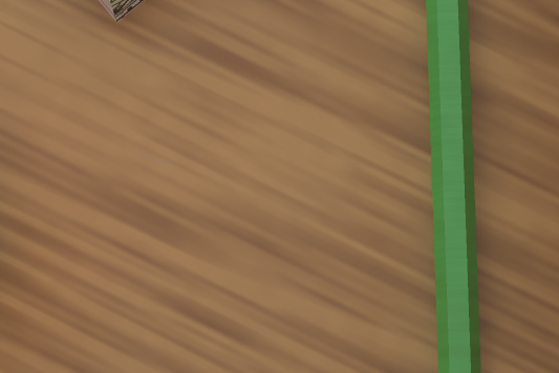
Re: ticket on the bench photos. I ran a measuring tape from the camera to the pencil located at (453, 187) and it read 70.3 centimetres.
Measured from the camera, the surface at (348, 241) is 71 centimetres away.
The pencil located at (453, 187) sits 70.3 centimetres from the camera.
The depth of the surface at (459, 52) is 70.7 centimetres.
